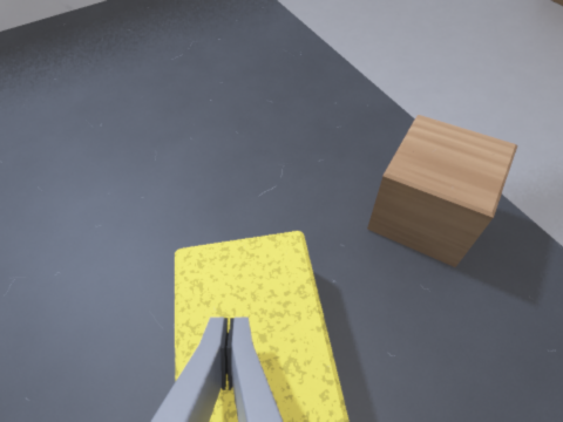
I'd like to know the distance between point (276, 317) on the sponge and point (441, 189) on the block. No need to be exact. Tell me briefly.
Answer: ~10 centimetres
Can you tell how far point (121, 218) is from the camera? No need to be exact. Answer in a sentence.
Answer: It's roughly 24 centimetres from the lens.
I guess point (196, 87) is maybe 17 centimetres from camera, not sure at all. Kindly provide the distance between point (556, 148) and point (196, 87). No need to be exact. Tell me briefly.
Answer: About 157 centimetres, straight-line.
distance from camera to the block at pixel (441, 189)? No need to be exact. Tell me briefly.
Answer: Approximately 18 centimetres.
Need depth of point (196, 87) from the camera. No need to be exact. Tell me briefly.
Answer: About 31 centimetres from the camera.
